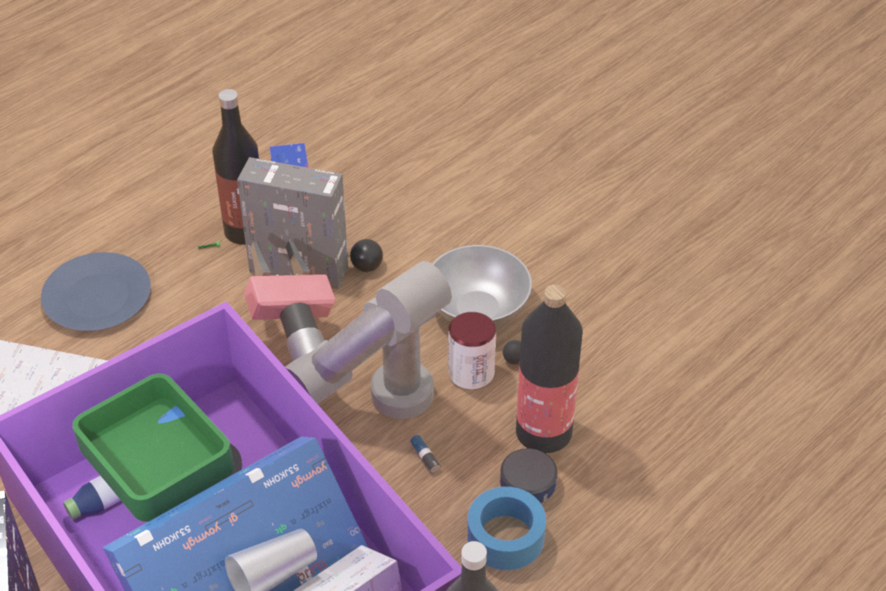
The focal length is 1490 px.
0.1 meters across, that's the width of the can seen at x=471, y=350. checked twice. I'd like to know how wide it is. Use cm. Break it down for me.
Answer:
Real size ~ 10.0 cm, as given
There's nothing to calculate: the width is 10.0 cm.
